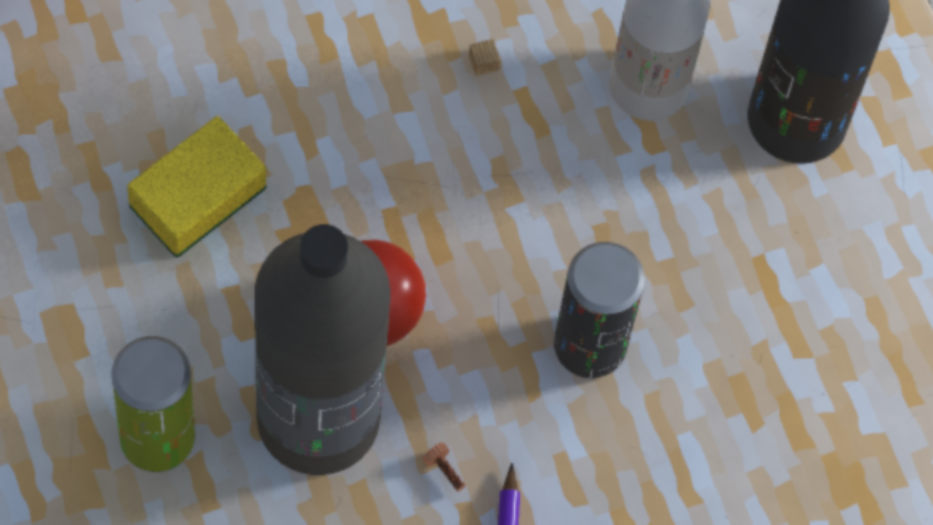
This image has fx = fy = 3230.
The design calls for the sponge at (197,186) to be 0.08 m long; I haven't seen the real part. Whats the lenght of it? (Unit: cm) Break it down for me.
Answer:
Depth ~ 232.8 cm
Edge pixels: (148, 224), (247, 146)
Apparent size = sqrt((247 - 148)**2 + (224 - 146)**2) = 126 px
Actual size = depth * apparent size / focal length = 232.8 * 126 / 3230 = 9.1 cm
